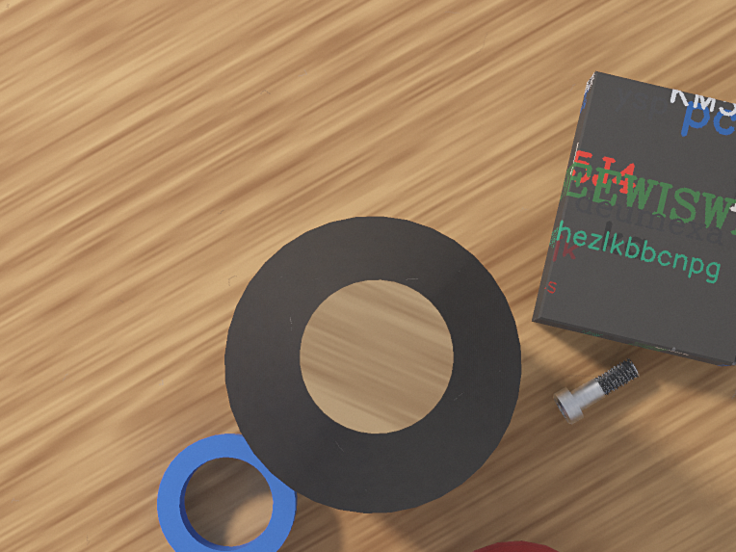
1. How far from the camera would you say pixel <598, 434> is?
673 mm
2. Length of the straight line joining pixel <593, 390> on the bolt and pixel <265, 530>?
123 mm
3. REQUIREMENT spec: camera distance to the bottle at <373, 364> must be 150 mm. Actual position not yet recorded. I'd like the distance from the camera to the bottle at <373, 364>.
374 mm
